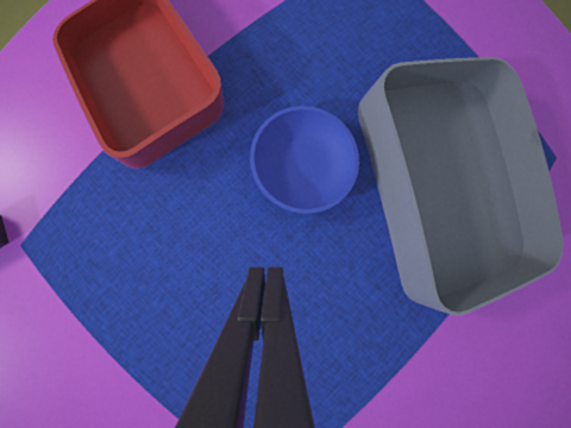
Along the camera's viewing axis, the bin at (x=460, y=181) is 29.8 cm out.
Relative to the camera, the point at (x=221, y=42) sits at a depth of 28.9 cm.
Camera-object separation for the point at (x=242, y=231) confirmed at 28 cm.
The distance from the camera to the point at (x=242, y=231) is 28 cm.
